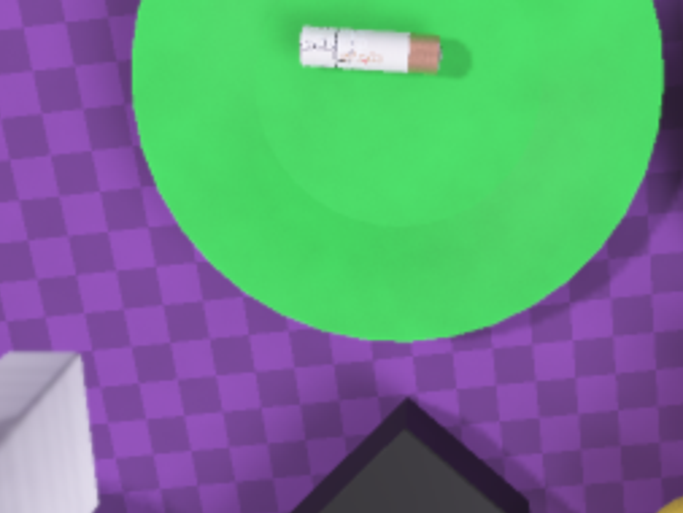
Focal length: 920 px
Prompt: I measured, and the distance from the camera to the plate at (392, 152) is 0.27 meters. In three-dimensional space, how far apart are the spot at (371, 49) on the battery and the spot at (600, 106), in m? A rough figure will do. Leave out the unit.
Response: 0.07

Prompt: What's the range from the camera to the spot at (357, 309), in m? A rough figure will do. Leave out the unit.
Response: 0.27

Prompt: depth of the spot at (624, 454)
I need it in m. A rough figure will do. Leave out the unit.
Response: 0.29

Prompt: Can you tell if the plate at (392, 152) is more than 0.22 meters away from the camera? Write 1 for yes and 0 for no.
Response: 1

